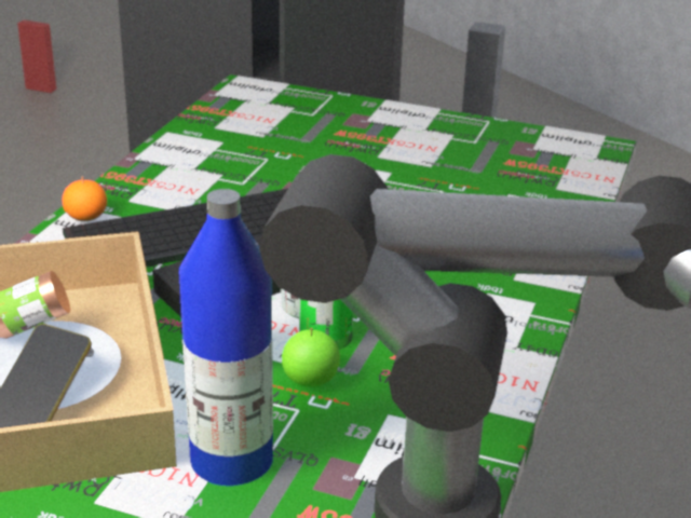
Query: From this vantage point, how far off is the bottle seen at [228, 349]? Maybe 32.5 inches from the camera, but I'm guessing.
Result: 42.7 inches
